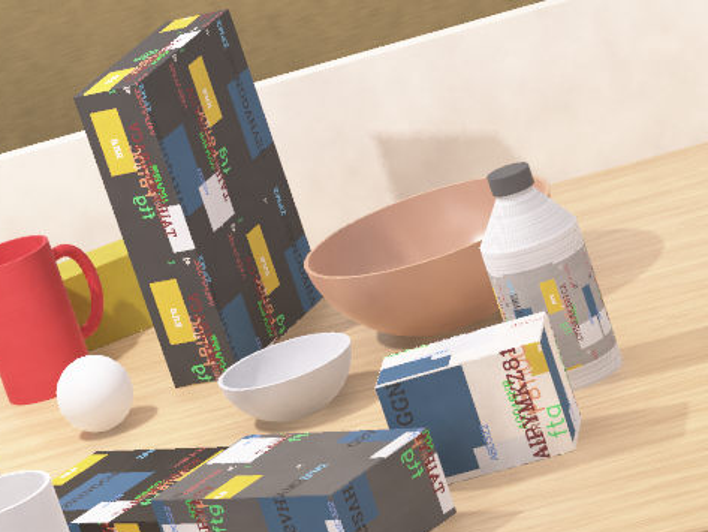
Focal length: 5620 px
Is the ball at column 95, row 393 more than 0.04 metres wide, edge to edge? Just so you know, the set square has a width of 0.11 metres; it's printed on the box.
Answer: Yes.
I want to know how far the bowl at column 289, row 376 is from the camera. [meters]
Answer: 4.06 metres.
